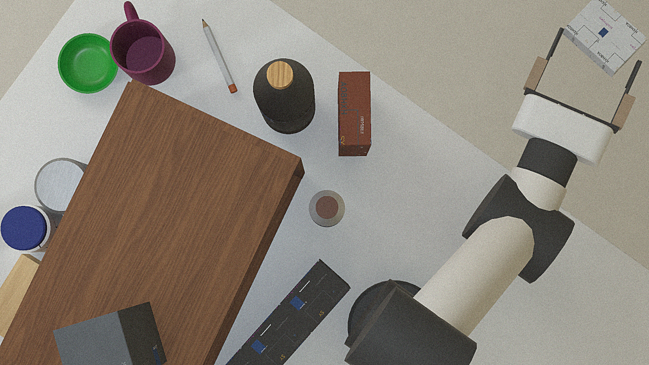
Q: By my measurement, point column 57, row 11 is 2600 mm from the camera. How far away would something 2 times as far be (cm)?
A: 520
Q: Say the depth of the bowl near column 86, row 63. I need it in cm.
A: 163.9
